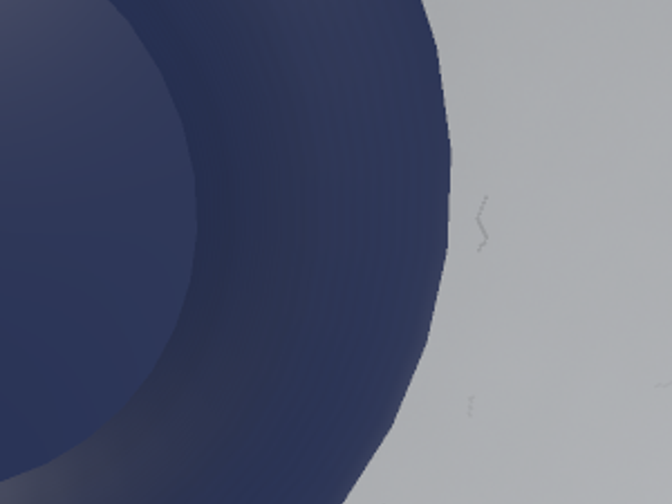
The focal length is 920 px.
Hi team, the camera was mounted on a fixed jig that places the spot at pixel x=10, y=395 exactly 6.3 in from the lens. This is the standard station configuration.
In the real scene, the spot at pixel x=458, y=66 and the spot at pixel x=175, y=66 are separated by 1.9 in, point to point.
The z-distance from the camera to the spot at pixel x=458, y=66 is 6.5 in.
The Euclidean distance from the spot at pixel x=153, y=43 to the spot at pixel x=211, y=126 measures 0.6 in.
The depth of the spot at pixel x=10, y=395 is 6.3 in.
